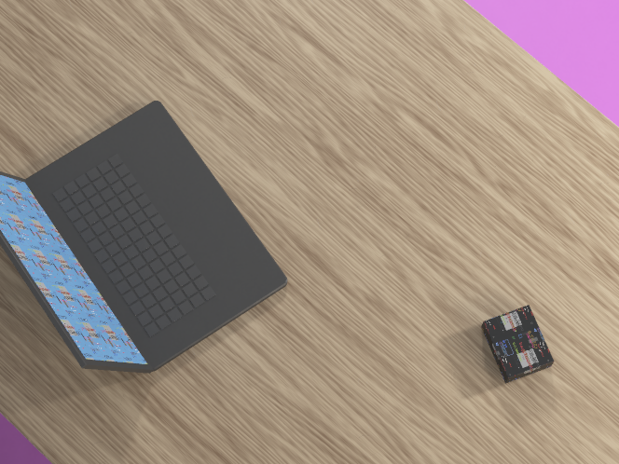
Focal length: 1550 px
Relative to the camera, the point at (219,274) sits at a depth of 2.21 metres.
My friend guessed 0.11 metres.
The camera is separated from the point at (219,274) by 2.21 metres.
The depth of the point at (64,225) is 2.24 metres.
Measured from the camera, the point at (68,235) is 2.23 metres away.
